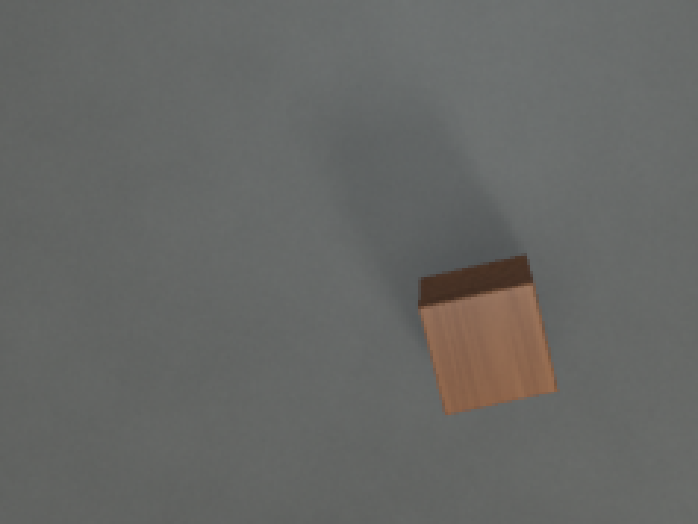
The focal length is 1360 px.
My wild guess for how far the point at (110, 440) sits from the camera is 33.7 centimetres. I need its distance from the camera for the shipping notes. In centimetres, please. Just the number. 39.4
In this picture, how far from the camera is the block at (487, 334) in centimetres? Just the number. 34.8
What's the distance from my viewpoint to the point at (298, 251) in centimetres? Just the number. 37.7
